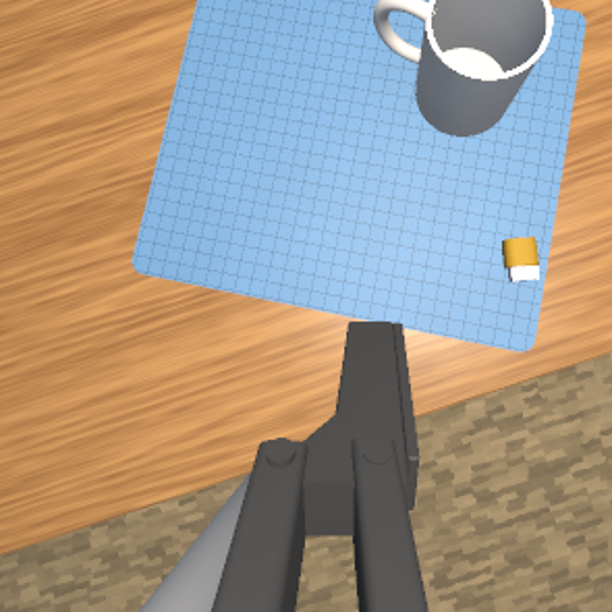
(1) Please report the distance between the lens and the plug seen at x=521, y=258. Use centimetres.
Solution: 33.3 centimetres
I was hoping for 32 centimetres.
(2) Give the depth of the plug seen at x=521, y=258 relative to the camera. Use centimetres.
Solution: 33.3 centimetres
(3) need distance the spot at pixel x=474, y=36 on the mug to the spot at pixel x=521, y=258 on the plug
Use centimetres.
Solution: 15.8 centimetres
